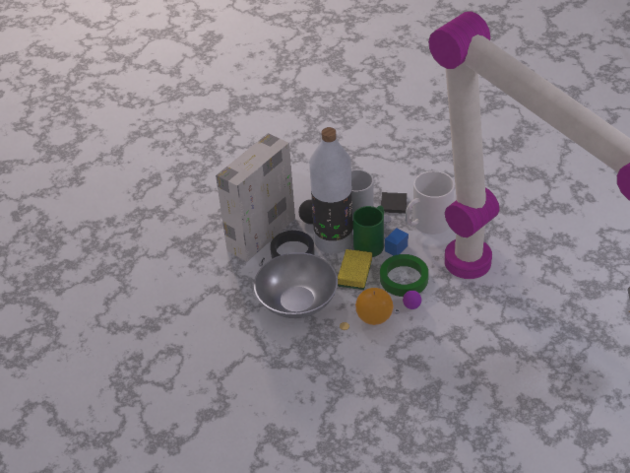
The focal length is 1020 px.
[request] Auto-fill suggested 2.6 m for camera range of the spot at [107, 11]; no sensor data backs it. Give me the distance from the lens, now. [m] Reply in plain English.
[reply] That's 3.05 m.
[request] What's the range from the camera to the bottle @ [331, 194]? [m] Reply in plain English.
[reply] Depth: 2.15 m.
